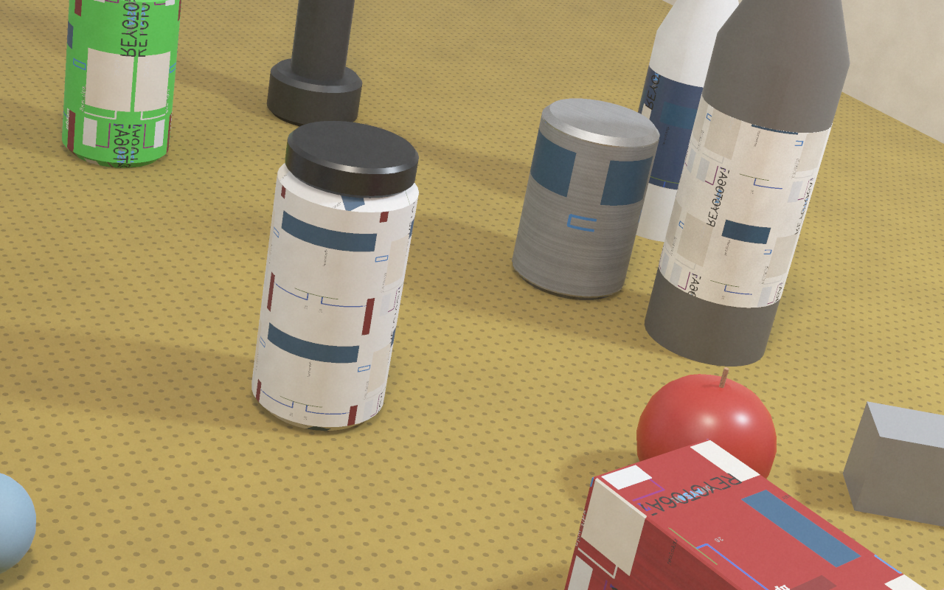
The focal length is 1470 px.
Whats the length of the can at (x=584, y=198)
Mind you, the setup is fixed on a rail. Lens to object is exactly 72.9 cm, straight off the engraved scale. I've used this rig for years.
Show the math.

Depth = 72.9 cm (your figure)
Opposite edges: (559, 295), (606, 102)
Apparent size = sqrt((606 - 559)**2 + (295 - 102)**2) = 199 px
Actual size = depth * apparent size / focal length = 72.9 * 199 / 1470 = 9.9 cm
